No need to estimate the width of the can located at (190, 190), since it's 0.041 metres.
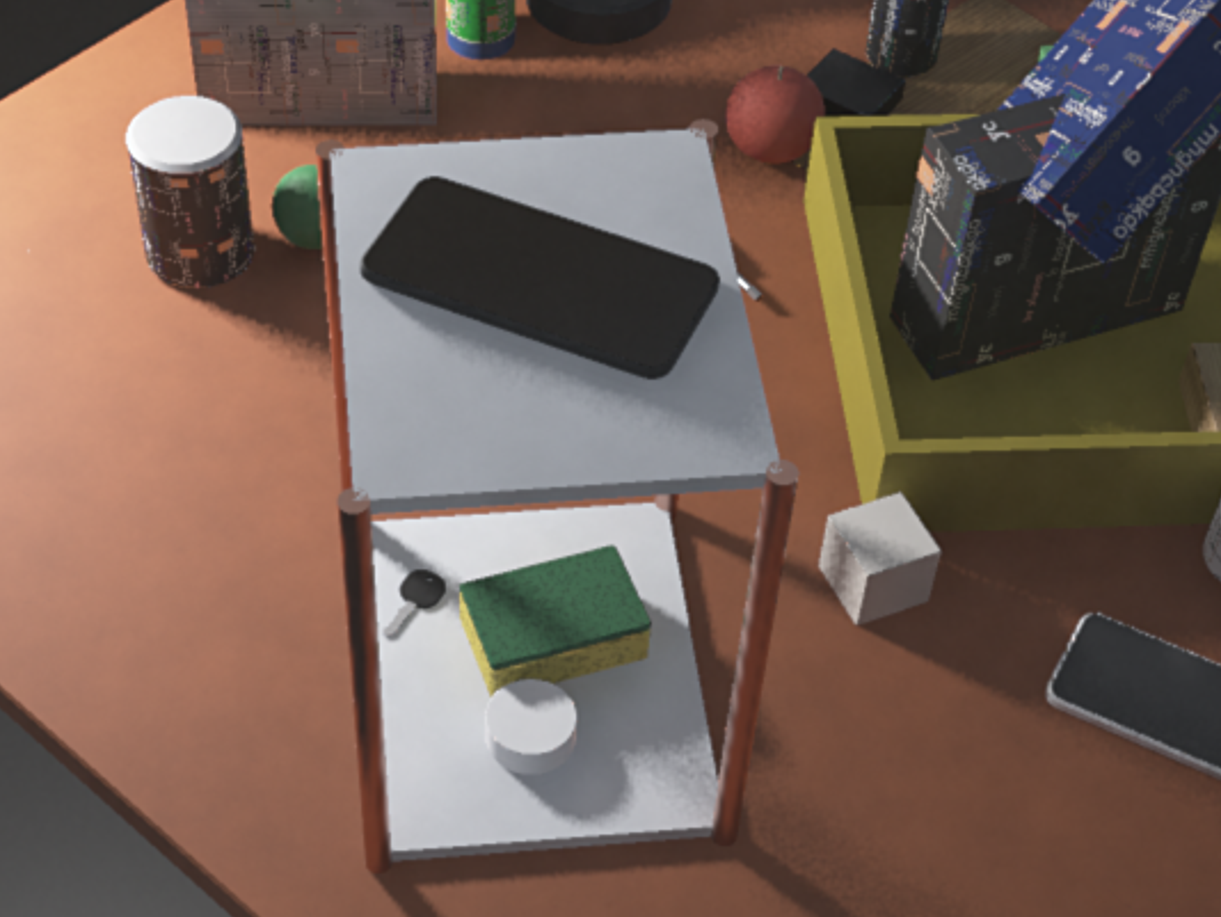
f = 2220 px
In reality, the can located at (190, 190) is 0.041 metres wide.
